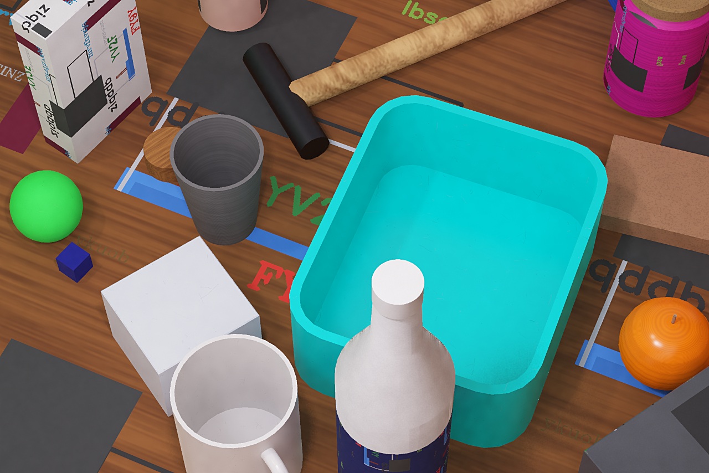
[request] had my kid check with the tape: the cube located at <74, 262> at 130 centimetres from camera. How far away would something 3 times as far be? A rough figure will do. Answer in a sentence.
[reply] It works out to 390 centimetres.
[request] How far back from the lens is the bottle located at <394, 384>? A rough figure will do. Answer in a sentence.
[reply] That's 101 centimetres.
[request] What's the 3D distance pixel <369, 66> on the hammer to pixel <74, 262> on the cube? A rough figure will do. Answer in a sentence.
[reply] It comes to 30 centimetres.
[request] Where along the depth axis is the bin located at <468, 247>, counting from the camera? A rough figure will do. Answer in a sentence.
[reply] It's 132 centimetres away.
